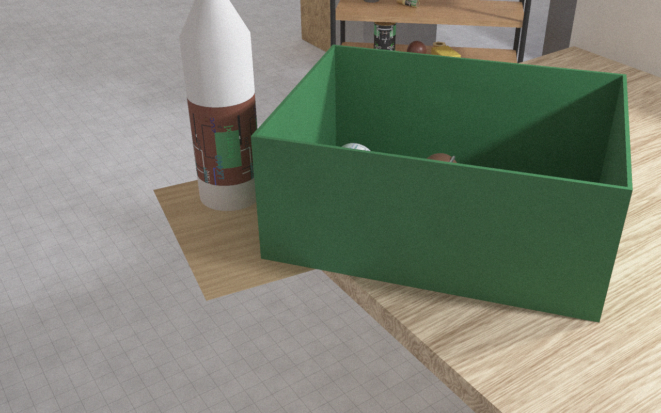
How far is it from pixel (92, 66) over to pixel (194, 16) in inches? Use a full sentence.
As the crow flies, pixel (92, 66) to pixel (194, 16) is 93.9 inches.
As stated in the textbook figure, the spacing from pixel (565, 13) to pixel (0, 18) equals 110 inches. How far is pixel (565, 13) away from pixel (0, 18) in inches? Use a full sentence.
Pixel (565, 13) and pixel (0, 18) are 110 inches apart.
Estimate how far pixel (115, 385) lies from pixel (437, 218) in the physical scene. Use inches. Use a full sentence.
Going straight from pixel (437, 218) to pixel (115, 385) covers 39.9 inches.
